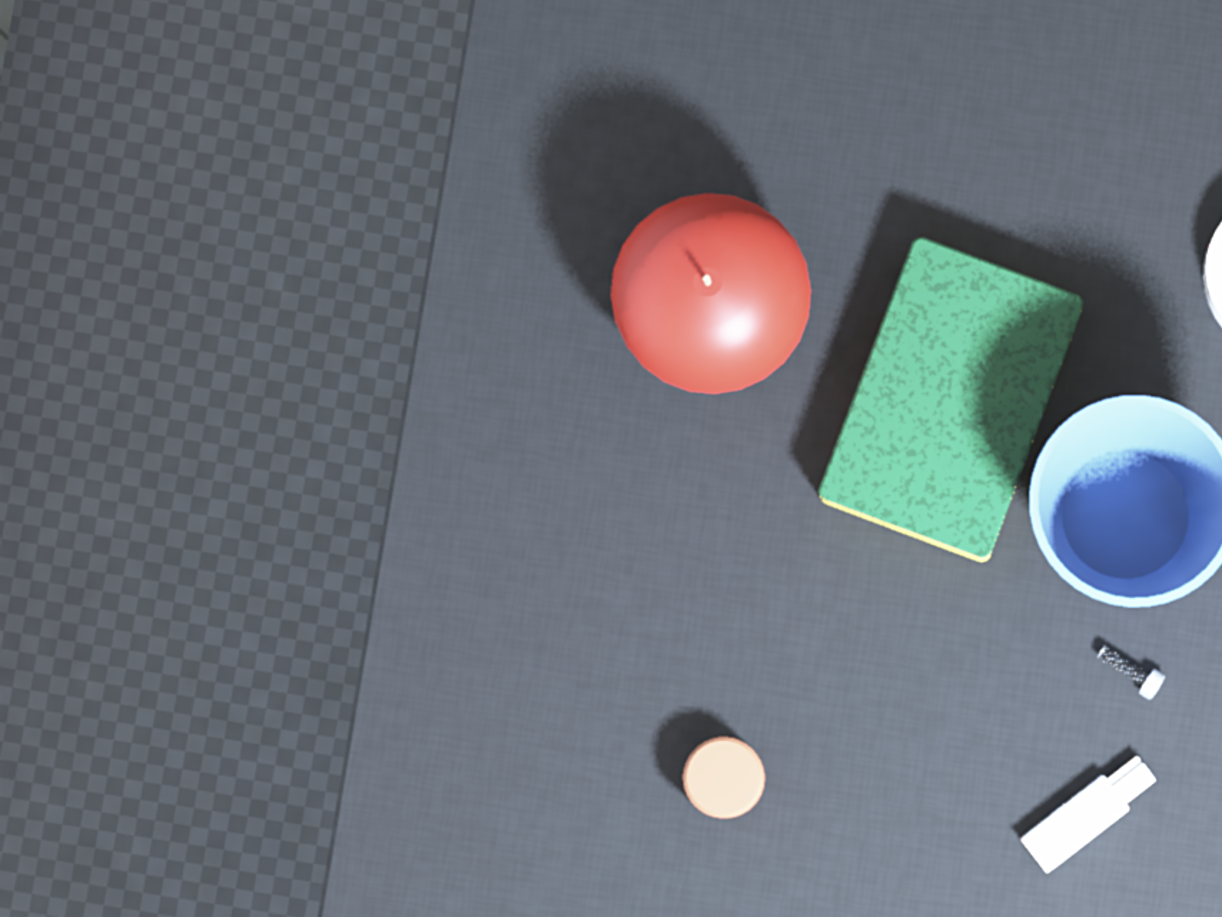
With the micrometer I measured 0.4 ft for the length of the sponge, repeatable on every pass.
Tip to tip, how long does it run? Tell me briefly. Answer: The longest visible dimension of the sponge is 0.4 ft.
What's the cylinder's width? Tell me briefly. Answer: The physical width of the cylinder comes out to 0.1 ft.
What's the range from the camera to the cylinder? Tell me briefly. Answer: The depth of the cylinder is 6.5 ft.
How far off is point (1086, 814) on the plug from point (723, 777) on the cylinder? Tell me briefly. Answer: Going straight from point (723, 777) on the cylinder to point (1086, 814) on the plug covers 0.5 ft.
